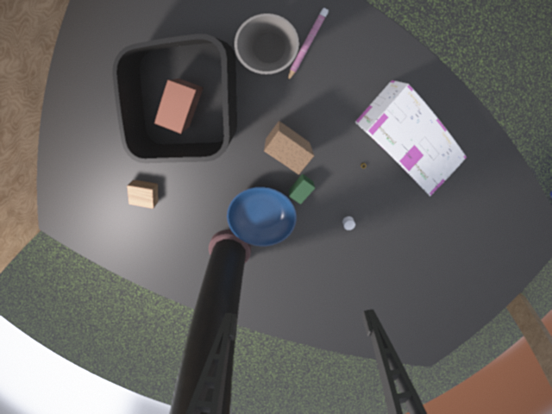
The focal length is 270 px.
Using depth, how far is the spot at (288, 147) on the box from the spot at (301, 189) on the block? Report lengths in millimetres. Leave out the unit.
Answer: 103
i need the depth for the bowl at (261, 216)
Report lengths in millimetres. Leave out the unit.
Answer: 528
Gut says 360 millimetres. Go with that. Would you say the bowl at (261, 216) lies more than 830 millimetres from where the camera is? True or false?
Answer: False.
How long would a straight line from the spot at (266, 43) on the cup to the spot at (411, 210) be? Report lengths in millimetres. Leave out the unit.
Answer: 429
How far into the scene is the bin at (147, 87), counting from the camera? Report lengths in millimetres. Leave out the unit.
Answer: 401
